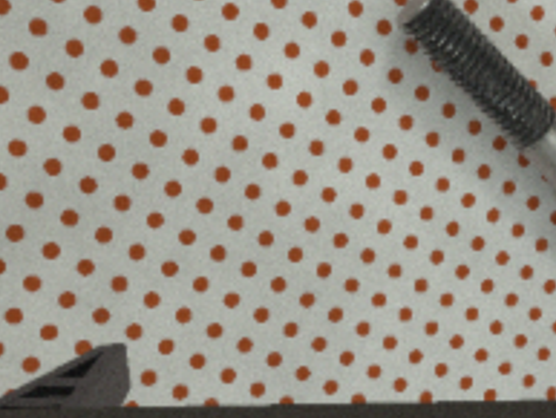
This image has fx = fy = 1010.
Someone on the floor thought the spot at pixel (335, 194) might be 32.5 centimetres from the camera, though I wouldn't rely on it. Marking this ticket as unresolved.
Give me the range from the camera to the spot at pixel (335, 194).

About 28.7 centimetres.

